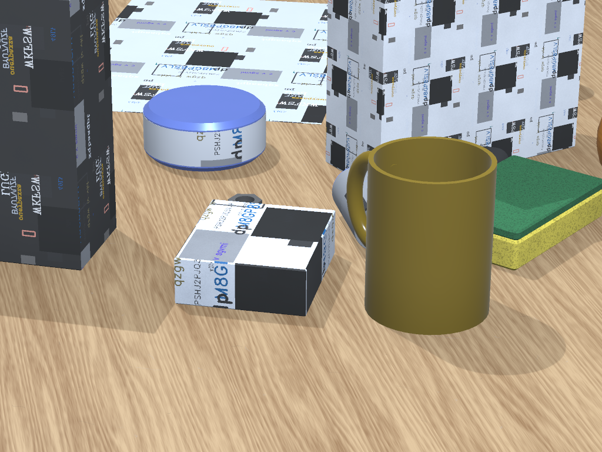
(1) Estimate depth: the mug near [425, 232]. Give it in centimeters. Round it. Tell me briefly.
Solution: 100 cm.
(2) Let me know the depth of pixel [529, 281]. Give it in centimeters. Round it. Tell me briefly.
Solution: Pixel [529, 281] sits about 109 cm away.
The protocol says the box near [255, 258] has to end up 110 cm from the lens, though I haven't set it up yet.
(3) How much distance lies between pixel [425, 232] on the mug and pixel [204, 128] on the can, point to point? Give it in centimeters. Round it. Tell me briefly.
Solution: Straight line: 27 cm.
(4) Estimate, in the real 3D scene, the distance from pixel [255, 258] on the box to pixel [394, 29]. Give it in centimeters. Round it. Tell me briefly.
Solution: 21 cm
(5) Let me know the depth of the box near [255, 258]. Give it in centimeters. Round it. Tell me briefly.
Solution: 105 cm, roughly.
